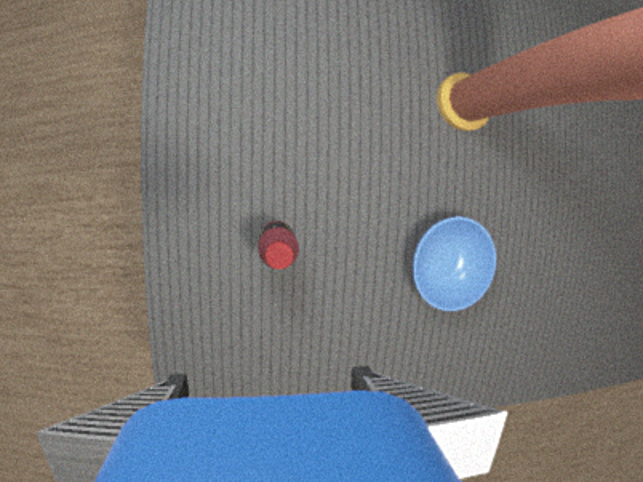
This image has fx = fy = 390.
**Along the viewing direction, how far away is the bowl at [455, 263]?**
0.598m

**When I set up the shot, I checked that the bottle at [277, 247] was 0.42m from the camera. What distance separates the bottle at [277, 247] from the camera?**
0.42m

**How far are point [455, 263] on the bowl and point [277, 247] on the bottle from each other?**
0.316m

